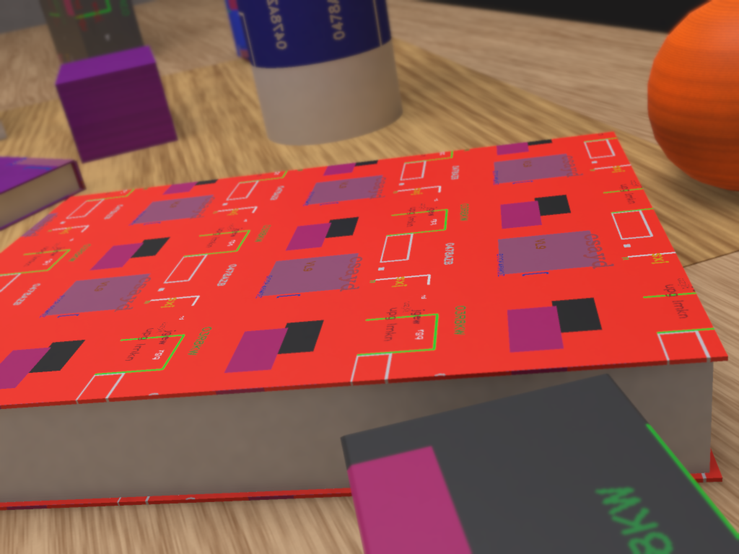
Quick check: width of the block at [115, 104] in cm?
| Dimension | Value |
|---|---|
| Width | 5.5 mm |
I think there's been a mix-up: it looks like 5.5 cm, not 5.5 mm.
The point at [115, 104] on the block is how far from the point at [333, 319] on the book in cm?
31.3 cm
